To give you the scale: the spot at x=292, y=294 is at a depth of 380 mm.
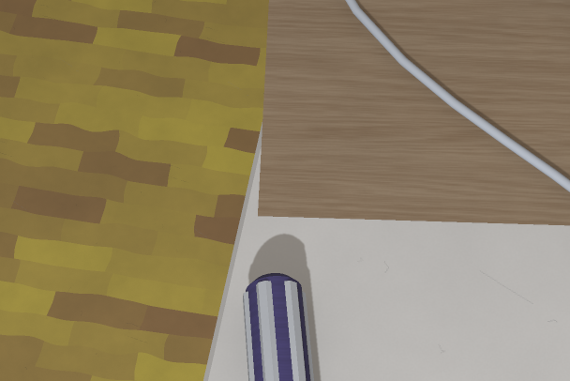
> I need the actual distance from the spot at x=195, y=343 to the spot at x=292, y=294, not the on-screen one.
655 mm.
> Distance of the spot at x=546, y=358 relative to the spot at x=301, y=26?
138 mm.
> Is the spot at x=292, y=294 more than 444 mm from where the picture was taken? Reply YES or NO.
NO.
